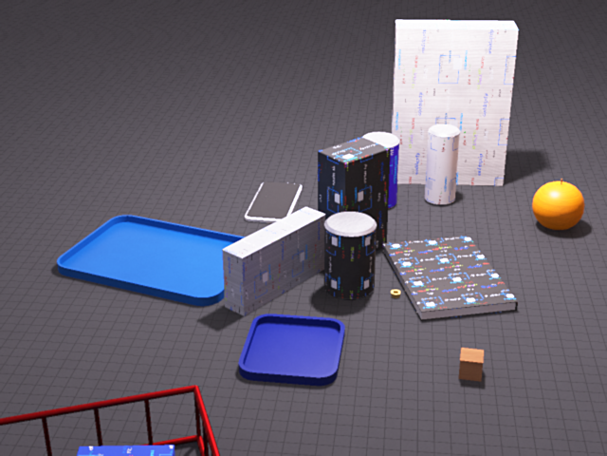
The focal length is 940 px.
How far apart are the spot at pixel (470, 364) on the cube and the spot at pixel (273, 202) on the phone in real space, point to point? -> approx 22.4 in
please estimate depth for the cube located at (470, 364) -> 46.3 in.
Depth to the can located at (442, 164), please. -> About 63 in.
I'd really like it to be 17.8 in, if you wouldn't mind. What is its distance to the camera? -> 63 in.
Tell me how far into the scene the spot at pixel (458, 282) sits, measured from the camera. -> About 54.1 in from the camera.
